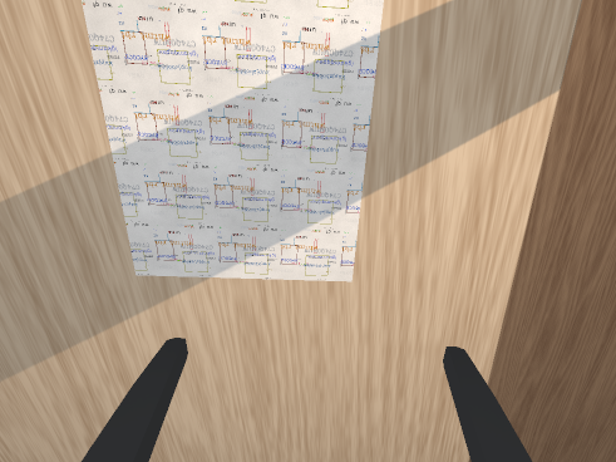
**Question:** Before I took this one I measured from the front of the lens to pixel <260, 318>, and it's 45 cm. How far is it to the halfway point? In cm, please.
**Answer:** 22.5 cm

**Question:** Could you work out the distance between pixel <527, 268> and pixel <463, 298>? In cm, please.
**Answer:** approximately 107.6 cm

